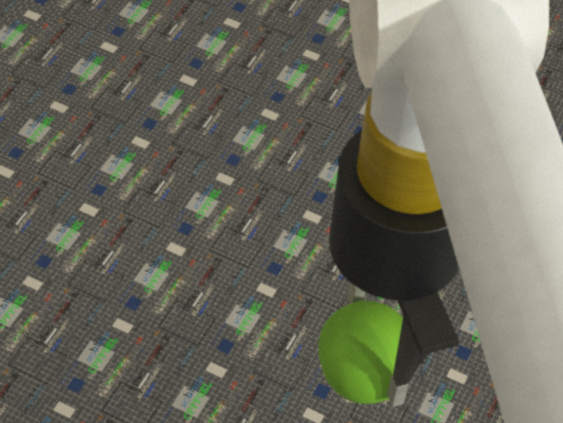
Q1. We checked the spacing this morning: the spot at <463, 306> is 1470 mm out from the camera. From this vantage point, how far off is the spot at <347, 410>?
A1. That's 1385 mm.

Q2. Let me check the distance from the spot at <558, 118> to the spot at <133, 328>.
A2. It comes to 610 mm.

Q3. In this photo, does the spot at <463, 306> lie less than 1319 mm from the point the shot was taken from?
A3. no

